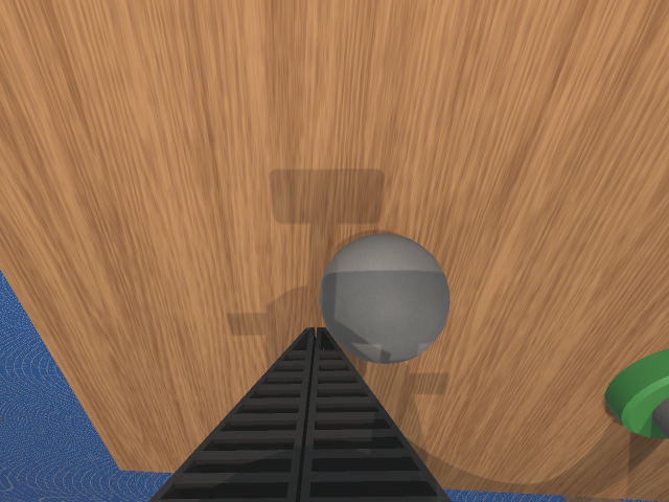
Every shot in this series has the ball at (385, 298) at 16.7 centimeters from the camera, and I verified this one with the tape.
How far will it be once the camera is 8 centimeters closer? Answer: 8.7 centimeters.
